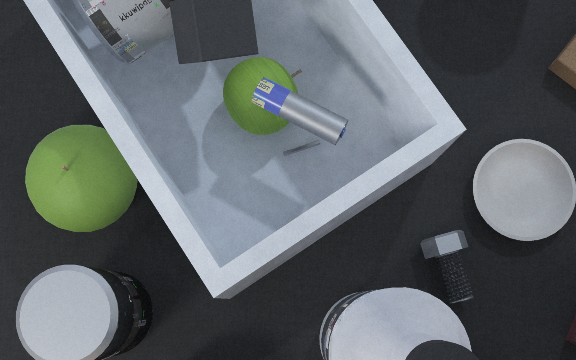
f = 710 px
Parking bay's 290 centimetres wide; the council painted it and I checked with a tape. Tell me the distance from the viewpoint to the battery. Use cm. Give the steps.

Actual size ~ 2.0 cm
Edges: (293, 123), (306, 98)
Size in pixels = sqrt((306 - 293)**2 + (123 - 98)**2) = 28 px
Distance = focal length * actual size / size in pixels = 710 * 2.0 / 28 = 50.7 cm
